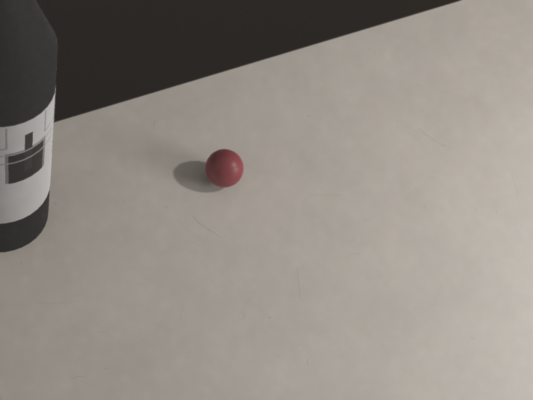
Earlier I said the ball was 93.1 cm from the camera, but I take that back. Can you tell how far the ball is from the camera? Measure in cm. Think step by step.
Actual size: about 3.1 cm
Edges: (205, 168), (243, 168)
Apparent size = 243 - 205 = 38 px
Focal length: about 900 px
Distance = focal length * actual size / apparent size = 900 * 3.1 / 38 = 73.4 cm
